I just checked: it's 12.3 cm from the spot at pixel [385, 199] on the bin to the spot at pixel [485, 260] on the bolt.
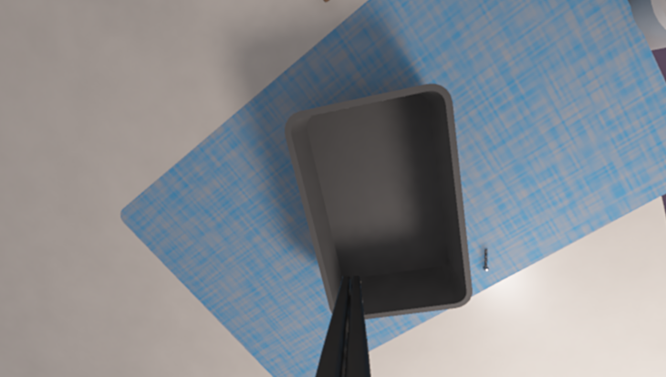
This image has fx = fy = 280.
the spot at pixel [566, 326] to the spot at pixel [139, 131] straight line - 49.6 cm
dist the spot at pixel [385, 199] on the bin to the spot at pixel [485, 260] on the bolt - 12.3 cm
